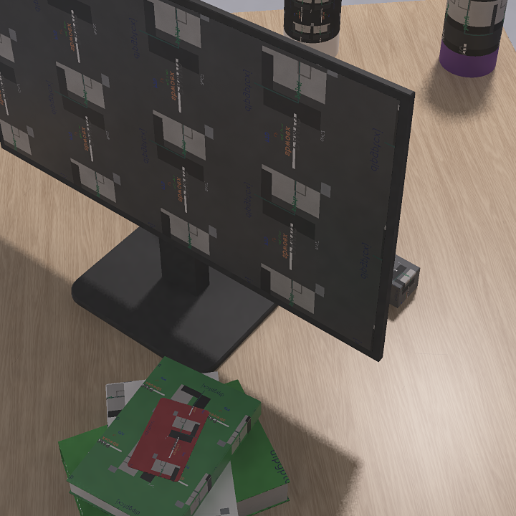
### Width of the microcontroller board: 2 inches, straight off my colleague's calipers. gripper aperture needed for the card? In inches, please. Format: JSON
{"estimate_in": 2.1}

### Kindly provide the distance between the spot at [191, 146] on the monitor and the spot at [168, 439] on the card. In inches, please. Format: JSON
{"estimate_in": 11.7}

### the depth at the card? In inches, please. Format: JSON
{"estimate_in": 42}

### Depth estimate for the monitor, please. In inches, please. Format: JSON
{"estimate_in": 44.1}

